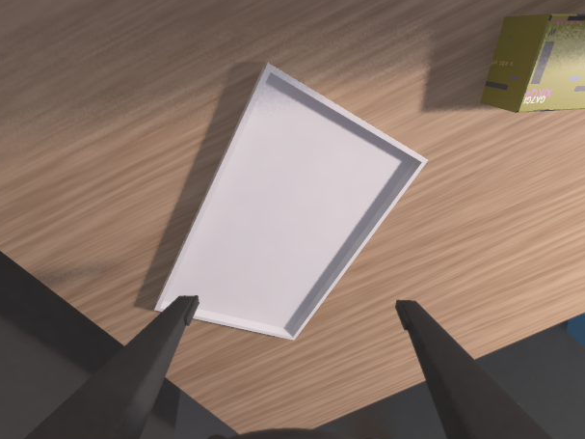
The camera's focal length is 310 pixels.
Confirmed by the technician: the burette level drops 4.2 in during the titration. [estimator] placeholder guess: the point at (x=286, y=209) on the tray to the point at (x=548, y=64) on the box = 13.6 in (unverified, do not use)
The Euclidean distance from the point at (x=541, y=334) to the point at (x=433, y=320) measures 87.6 in.
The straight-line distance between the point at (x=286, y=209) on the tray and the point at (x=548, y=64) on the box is 6.5 in.
